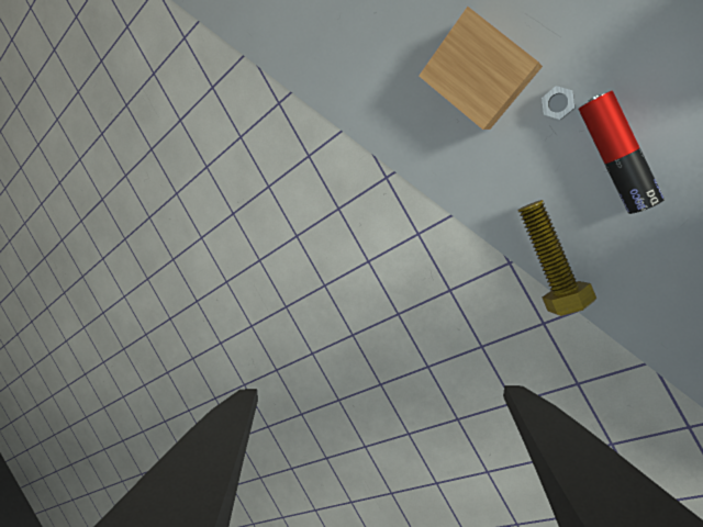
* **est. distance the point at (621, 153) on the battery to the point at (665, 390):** 5.8 in
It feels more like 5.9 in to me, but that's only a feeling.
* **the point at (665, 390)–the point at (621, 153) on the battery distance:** 5.8 in
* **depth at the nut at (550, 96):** 10.5 in
